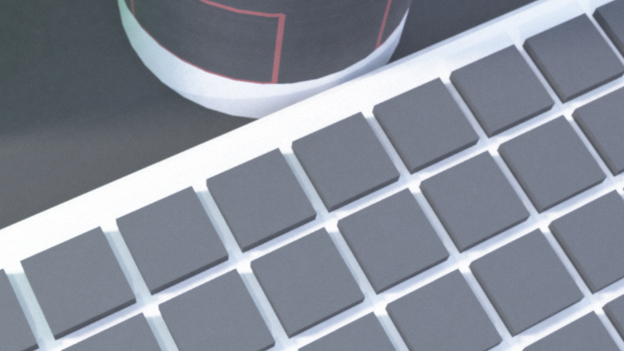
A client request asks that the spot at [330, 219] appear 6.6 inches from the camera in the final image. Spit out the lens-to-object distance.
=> 8.3 inches.
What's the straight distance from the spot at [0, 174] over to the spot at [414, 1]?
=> 4 inches.
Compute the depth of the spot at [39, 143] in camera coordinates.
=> 8.9 inches.
